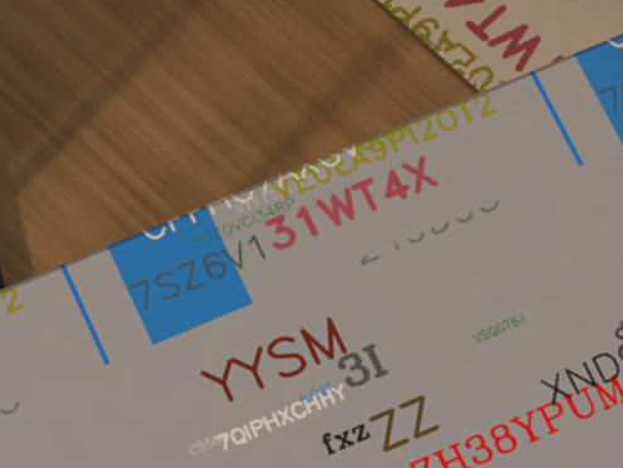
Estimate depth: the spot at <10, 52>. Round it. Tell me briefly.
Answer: It's 68 centimetres away.
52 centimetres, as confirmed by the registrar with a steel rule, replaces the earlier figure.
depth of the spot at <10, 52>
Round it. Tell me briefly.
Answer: 52 centimetres.
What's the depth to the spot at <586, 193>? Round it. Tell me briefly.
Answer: It's 27 centimetres away.
